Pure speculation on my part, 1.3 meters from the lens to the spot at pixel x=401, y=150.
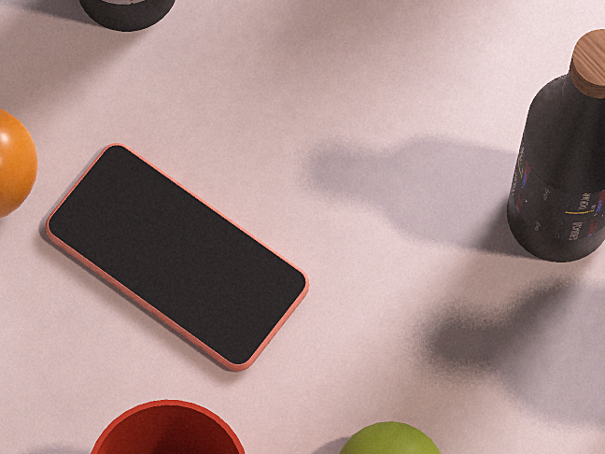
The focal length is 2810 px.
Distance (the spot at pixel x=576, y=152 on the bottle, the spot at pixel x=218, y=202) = 0.25 meters.
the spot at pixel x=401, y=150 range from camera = 1.61 meters.
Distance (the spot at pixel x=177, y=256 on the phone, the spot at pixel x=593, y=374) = 0.24 meters.
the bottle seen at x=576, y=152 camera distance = 1.45 meters.
